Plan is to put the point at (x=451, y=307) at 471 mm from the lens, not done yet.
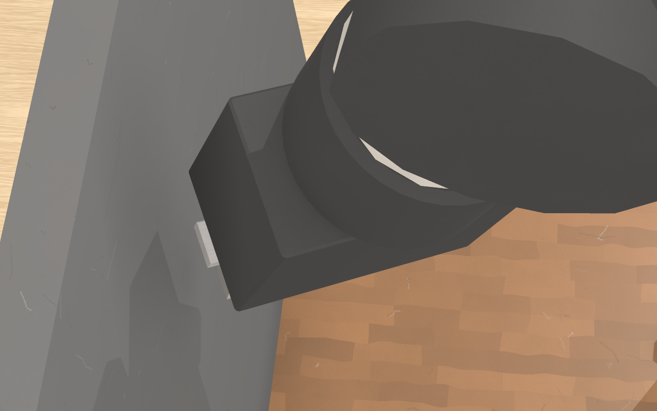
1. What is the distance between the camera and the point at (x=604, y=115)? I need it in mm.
295
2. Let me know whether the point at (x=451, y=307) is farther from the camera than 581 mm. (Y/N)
Y
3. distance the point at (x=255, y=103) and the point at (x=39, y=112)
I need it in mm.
62
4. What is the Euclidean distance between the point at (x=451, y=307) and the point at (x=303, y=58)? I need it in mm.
156
